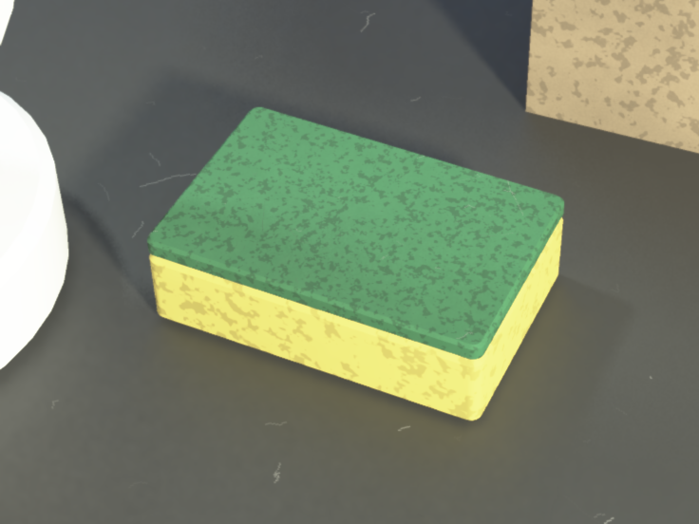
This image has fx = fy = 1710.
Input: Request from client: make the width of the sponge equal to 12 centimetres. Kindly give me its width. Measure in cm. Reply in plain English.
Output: It's about 7.2cm across.
